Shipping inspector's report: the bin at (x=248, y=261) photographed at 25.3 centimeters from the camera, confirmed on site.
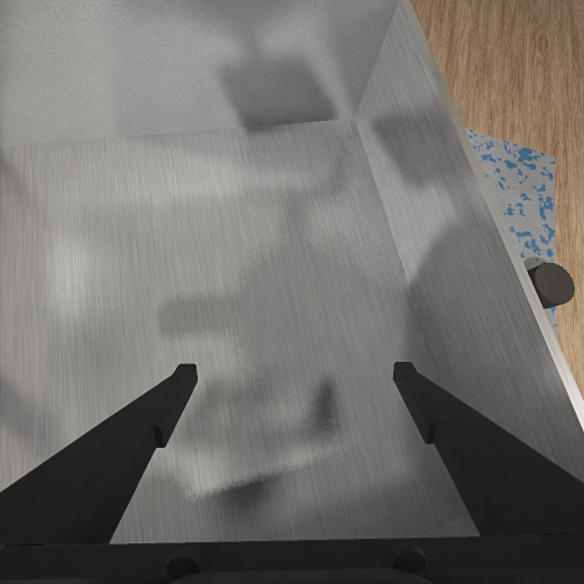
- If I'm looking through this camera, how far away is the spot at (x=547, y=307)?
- 27.1 centimeters
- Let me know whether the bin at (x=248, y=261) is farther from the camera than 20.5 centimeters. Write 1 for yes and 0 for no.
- 1
